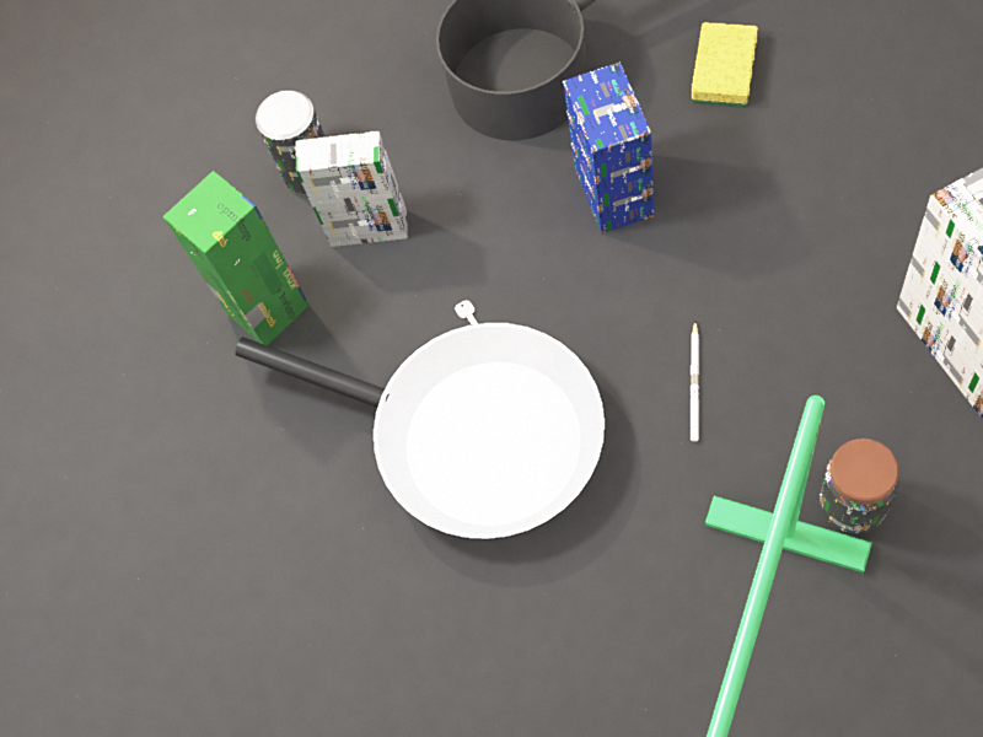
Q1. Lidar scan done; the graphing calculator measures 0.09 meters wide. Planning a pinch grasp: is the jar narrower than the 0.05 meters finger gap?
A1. No

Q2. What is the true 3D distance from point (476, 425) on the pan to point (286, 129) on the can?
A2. 0.39 meters

